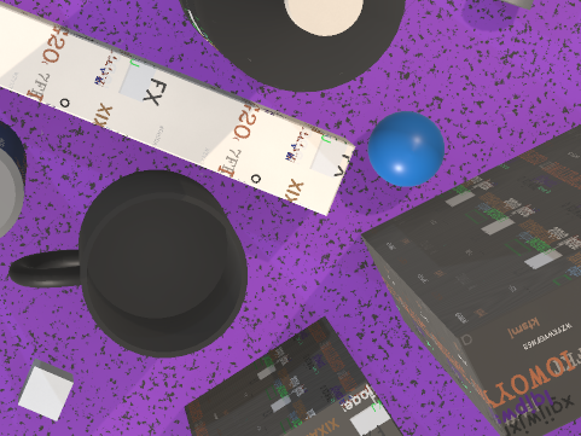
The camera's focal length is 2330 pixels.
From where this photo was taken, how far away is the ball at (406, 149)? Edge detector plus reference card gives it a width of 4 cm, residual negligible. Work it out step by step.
Real size = 4.0 cm (as stated)
Opposite edges: (369, 149), (443, 149)
Size in the image = 443 - 369 = 74 px
Distance from the camera = focal length * real size / size in the image = 2330 * 4.0 / 74 = 125.9 cm
